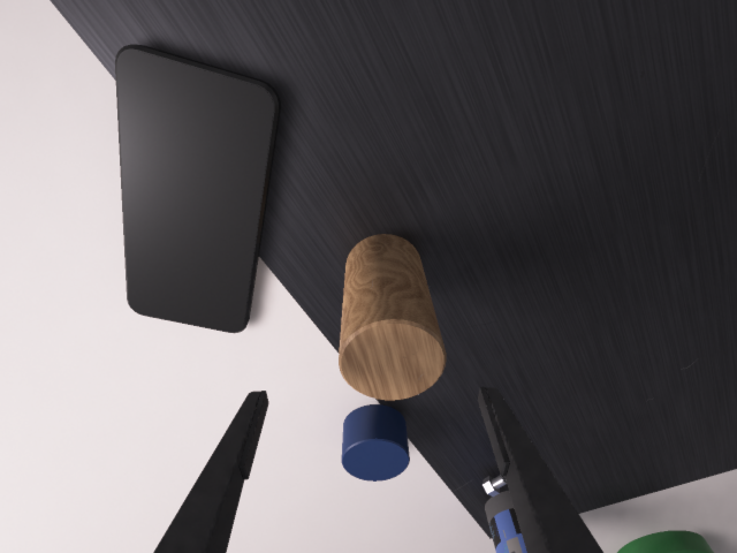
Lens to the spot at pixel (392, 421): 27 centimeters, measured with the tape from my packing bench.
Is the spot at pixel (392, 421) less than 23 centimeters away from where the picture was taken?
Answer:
no
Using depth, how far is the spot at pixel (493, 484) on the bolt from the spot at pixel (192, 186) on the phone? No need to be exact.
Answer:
~31 centimeters
